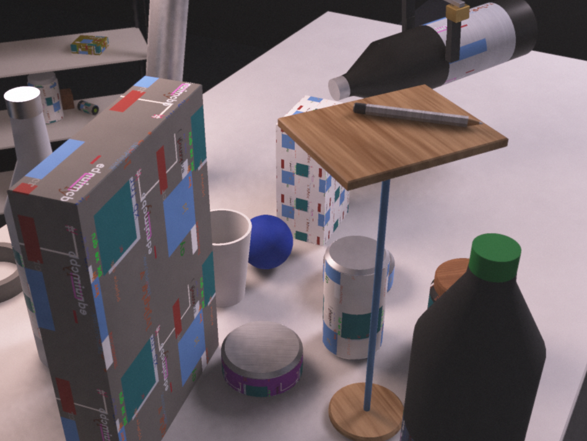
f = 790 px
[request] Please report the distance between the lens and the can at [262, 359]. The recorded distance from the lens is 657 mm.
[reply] 657 mm.
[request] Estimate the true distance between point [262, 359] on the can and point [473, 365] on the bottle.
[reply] Approx. 278 mm.
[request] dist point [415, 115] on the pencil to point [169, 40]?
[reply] Approx. 391 mm.
